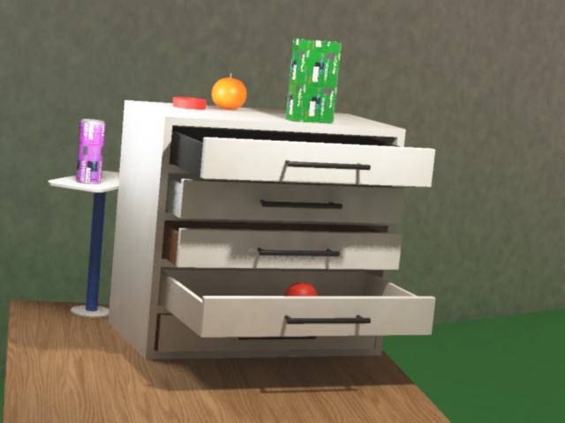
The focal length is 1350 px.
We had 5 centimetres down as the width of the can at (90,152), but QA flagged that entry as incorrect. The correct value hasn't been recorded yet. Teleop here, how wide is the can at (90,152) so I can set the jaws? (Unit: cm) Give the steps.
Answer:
Distance: about 284.5 cm
Opposite edges: (77, 151), (102, 152)
Size in the image = sqrt((102 - 77)^2 + (152 - 151)^2) = 25 px
Physical size = distance * size in the image / focal length = 284.5 * 25 / 1350 = 5.3 cm
